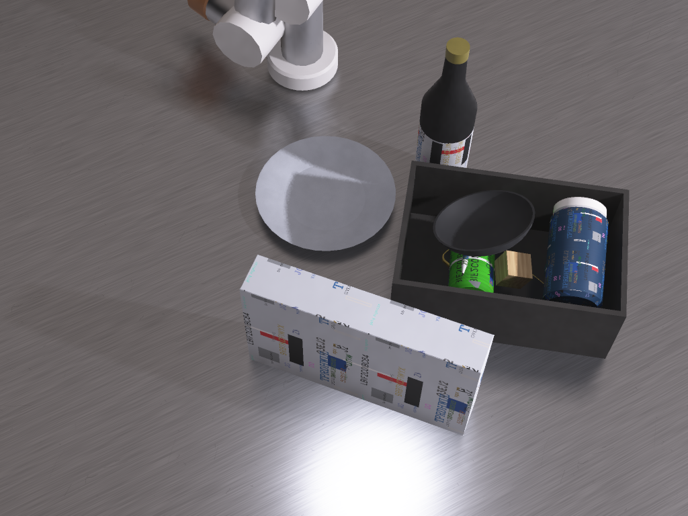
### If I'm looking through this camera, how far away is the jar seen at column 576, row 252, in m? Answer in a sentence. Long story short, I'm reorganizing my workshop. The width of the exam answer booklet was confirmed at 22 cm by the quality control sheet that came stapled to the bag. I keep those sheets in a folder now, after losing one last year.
Along the camera's viewing axis, the jar seen at column 576, row 252 is 1.37 metres out.

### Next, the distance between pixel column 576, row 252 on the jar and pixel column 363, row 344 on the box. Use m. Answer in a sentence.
Measured in 3D, the distance from pixel column 576, row 252 on the jar to pixel column 363, row 344 on the box is 0.32 metres.

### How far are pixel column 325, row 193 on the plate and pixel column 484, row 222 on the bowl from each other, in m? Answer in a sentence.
The vector from pixel column 325, row 193 on the plate to pixel column 484, row 222 on the bowl has a length of 0.26 metres.

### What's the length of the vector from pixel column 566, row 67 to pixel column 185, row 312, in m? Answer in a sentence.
The distance from pixel column 566, row 67 to pixel column 185, row 312 is 0.74 metres.

